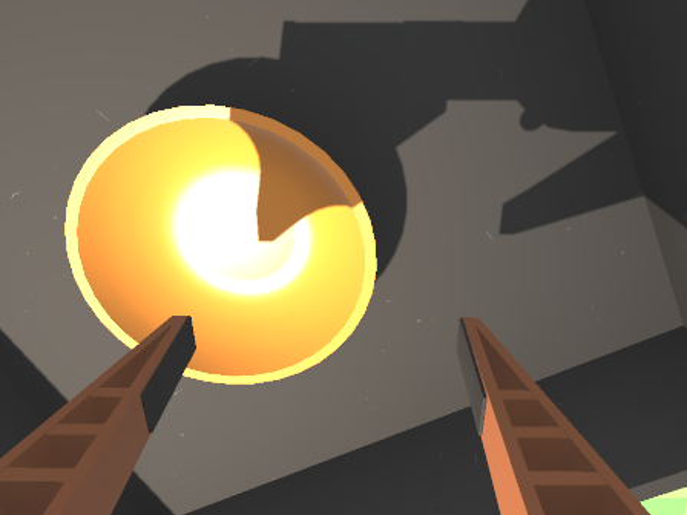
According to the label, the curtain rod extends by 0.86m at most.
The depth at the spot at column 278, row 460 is 0.2m.
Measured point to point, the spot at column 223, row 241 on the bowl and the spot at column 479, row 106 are 0.09m apart.
